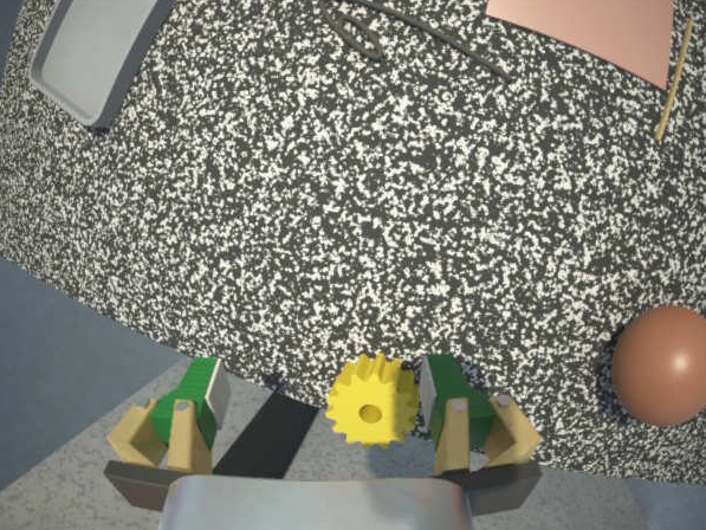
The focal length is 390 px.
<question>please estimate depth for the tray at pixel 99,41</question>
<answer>18.4 centimetres</answer>
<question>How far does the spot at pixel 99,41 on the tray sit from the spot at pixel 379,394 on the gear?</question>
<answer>26.6 centimetres</answer>
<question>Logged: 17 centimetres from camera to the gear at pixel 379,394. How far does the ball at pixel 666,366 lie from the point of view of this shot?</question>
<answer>11.6 centimetres</answer>
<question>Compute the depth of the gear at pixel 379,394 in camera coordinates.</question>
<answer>17 centimetres</answer>
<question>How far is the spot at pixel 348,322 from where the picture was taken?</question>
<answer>19.1 centimetres</answer>
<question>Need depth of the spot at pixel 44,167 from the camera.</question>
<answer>21.4 centimetres</answer>
